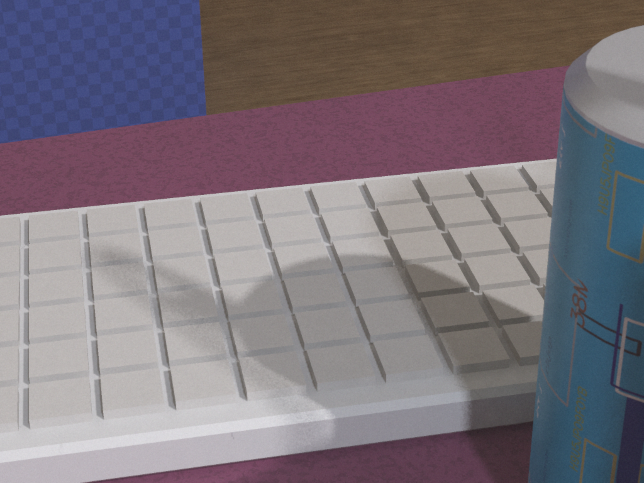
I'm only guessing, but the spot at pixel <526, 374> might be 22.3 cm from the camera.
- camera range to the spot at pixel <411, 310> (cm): 37.7
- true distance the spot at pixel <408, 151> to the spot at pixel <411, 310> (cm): 13.9
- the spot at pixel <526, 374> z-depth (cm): 35.4
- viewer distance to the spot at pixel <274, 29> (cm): 274.6
